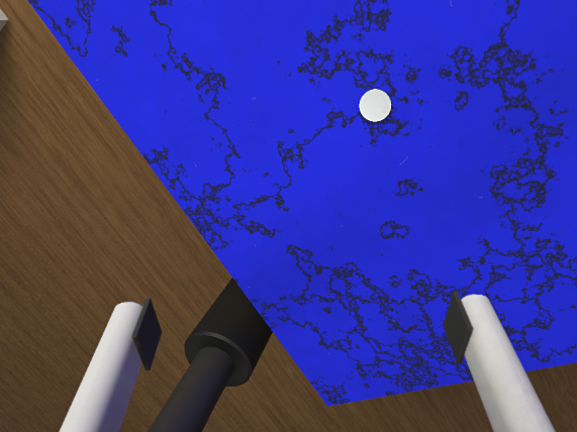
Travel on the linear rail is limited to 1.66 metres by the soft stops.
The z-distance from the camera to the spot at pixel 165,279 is 1.45 metres.
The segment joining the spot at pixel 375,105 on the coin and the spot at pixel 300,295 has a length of 0.21 metres.
